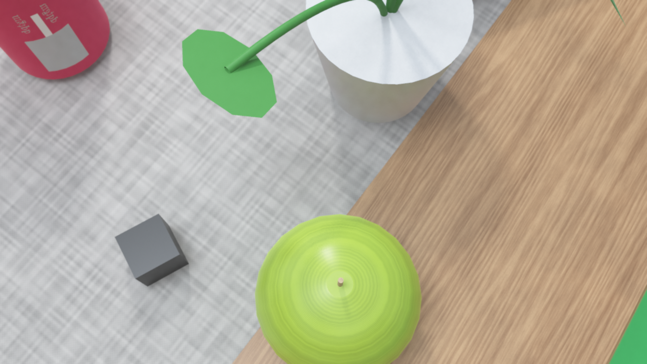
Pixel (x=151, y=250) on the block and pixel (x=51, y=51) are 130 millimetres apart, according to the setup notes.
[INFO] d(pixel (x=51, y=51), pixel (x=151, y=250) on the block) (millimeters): 130
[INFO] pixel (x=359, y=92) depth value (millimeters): 344
